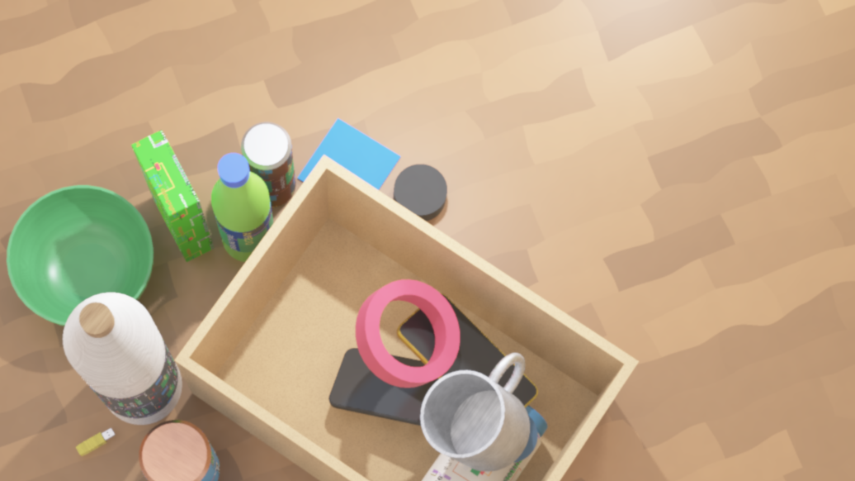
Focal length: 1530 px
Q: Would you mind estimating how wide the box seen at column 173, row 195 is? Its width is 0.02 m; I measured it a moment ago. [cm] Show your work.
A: Actual span ≈ 2.0 cm (your figure)
So the width is 2.0 cm.
